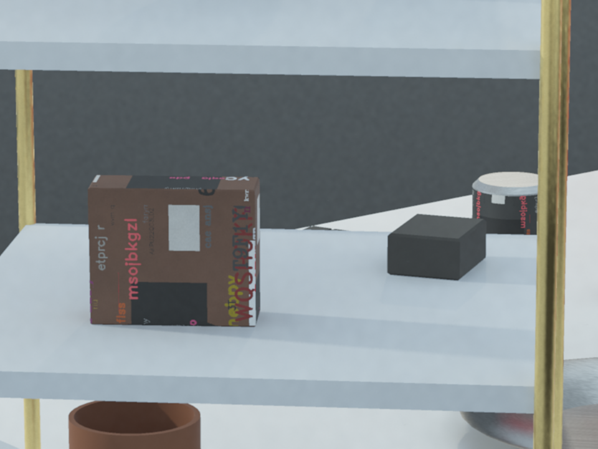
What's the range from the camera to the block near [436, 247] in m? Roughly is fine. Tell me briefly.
1.5 meters, roughly.

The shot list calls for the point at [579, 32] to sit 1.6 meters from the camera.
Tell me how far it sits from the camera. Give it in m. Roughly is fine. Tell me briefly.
Estimated at 7.1 meters.

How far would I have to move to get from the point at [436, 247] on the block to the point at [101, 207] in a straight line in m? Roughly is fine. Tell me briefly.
roughly 0.2 meters

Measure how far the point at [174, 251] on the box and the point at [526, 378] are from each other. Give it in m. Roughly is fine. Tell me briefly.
It's about 0.2 meters.

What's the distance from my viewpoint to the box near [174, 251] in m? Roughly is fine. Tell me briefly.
That's 1.5 meters.

